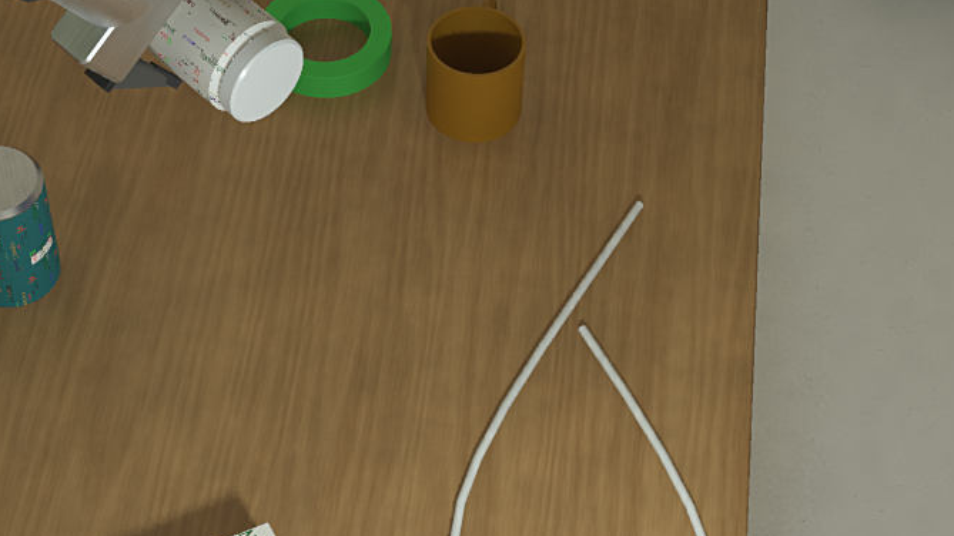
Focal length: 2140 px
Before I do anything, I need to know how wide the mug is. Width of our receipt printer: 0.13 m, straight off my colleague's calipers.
Roughly 0.08 m

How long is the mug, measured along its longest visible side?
Roughly 0.11 m

